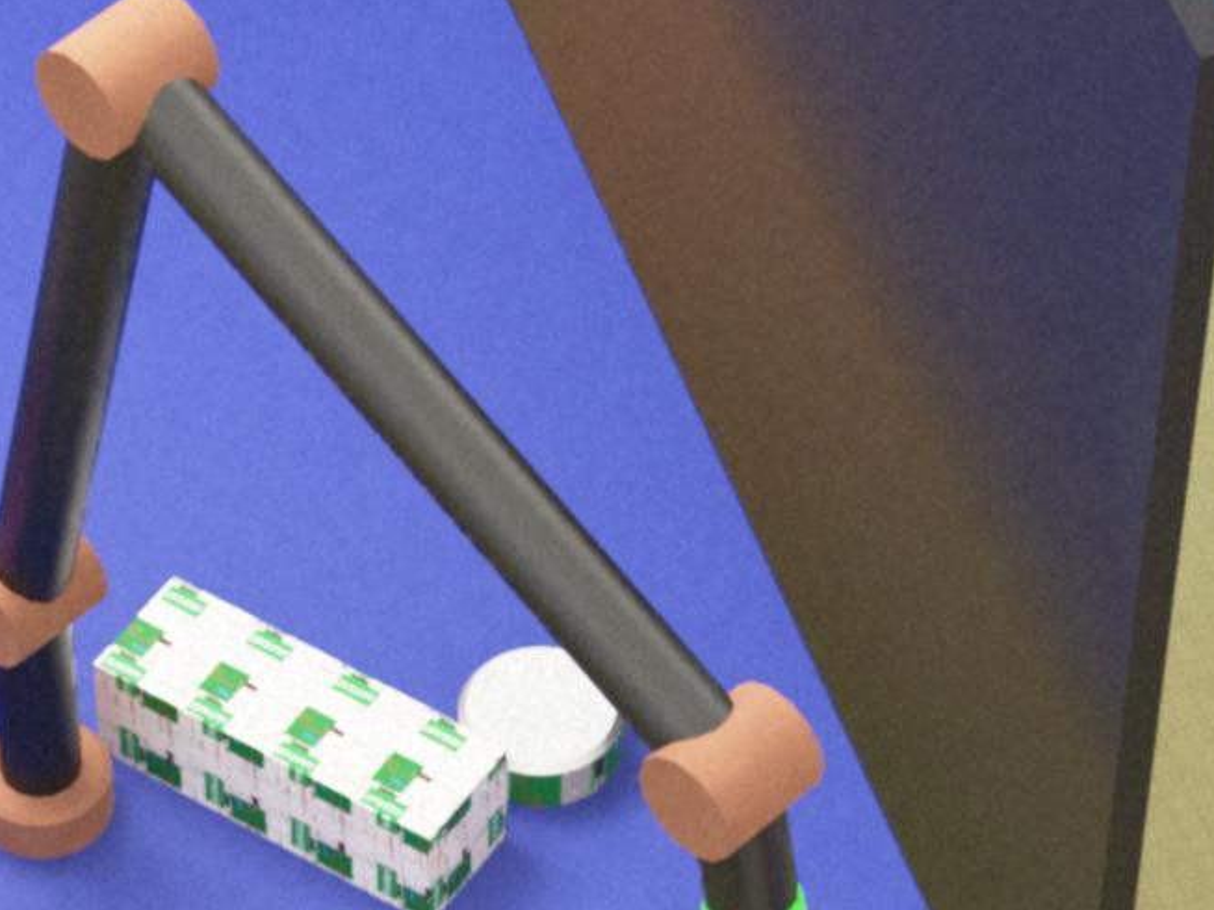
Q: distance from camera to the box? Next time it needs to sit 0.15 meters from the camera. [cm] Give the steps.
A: Physical size ≈ 9.6 cm
Opposite edges: (257, 831), (344, 665)
Size in pixels = sqrt((344 - 257)^2 + (831 - 665)^2) = 187 px
Focal length ≈ 6590 px
Depth = focal length * physical size / size in pixels = 6590 * 9.6 / 187 = 338.3 cm
